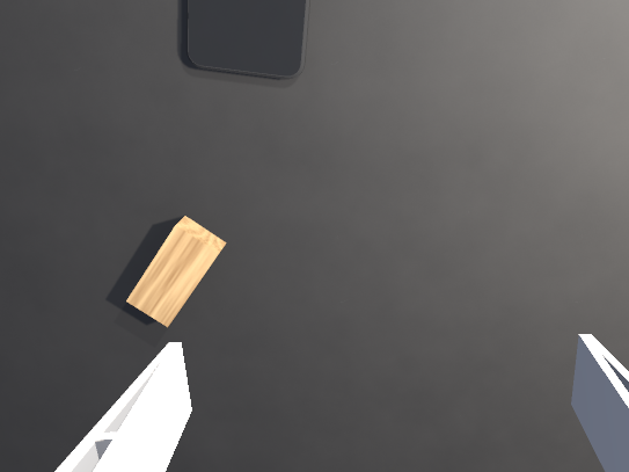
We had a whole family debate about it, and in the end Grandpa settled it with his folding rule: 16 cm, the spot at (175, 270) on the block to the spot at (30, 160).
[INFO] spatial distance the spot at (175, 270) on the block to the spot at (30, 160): 16 cm
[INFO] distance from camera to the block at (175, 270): 51.7 cm
